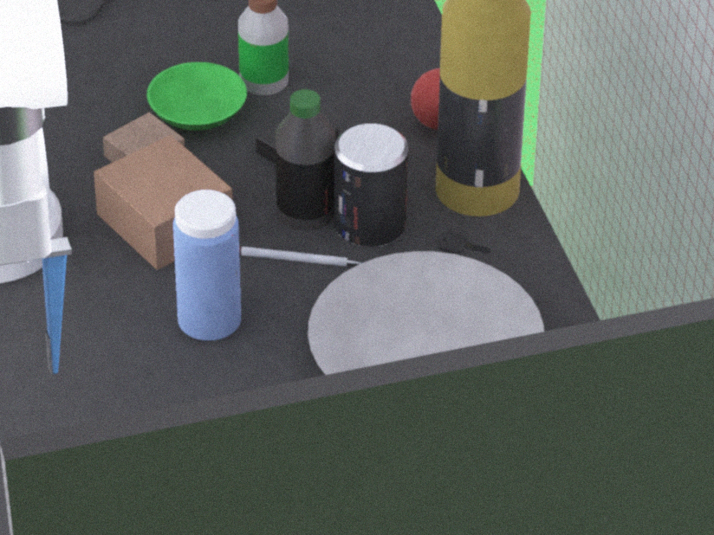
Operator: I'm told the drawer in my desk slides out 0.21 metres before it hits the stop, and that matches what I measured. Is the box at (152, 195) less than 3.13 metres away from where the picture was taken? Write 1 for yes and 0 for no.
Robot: 1
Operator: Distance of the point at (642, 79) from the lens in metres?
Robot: Somewhere near 3.28 metres.
